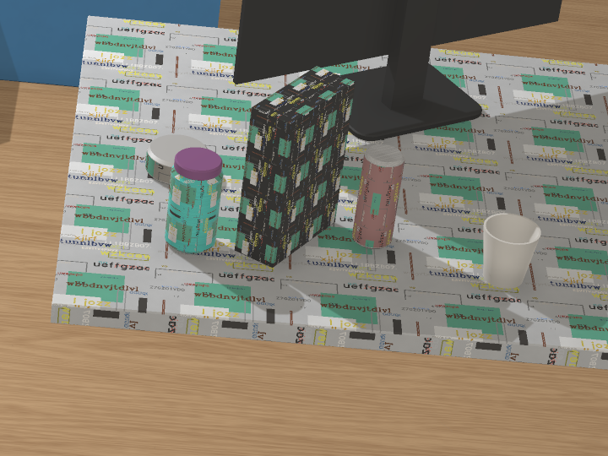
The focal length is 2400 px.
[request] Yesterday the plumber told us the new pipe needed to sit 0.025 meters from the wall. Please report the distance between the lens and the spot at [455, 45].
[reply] About 5.61 meters from the camera.
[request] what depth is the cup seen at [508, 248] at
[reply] Somewhere near 3.07 meters.
